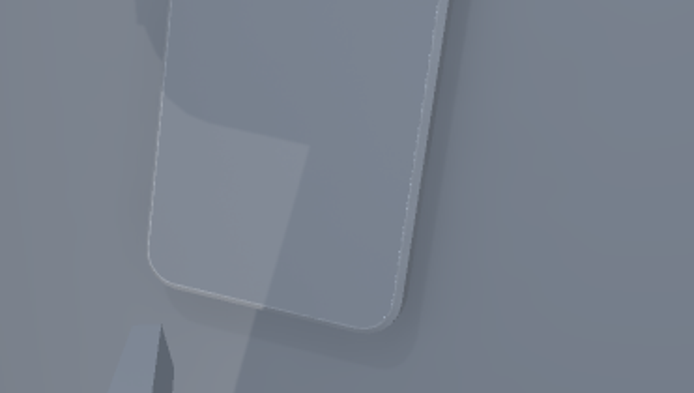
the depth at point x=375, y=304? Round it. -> Roughly 23 cm.
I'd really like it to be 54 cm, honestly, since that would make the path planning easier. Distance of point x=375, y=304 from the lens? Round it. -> Its depth is about 23 cm.
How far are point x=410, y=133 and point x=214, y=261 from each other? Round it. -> 6 cm
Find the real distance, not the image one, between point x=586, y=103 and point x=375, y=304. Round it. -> roughly 7 cm
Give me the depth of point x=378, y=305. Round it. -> The camera is 23 cm from point x=378, y=305.
